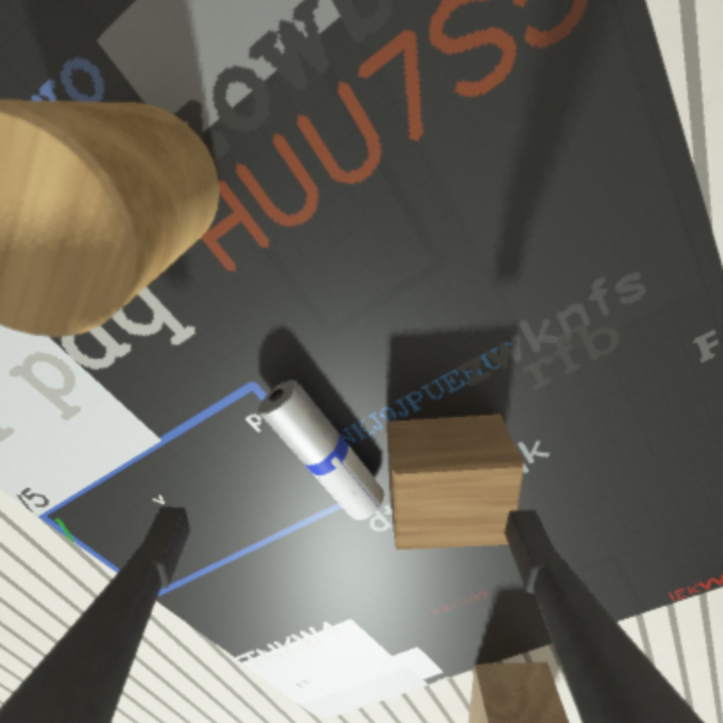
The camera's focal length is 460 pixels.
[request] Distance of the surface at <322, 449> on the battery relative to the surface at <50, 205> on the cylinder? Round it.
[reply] 12 cm
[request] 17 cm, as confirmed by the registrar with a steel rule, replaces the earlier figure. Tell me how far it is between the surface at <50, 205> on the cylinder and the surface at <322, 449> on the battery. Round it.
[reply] 17 cm
